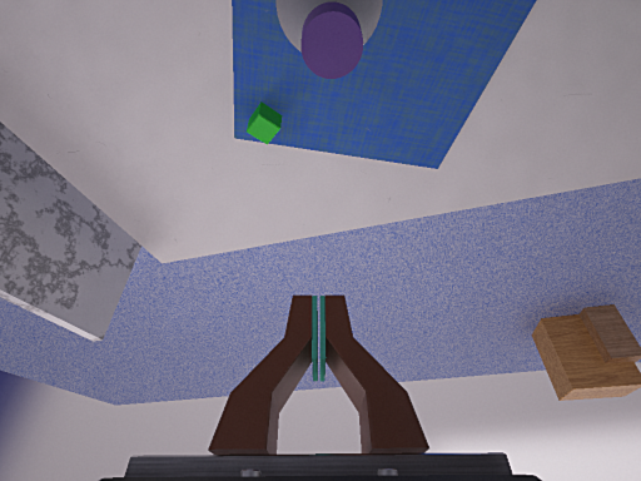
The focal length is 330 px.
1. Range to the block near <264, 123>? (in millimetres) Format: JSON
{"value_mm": 377}
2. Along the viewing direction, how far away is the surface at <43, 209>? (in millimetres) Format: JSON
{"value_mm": 524}
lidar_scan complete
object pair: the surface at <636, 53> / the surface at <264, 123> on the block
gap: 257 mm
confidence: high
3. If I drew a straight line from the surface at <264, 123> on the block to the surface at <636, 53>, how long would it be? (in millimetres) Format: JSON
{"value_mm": 257}
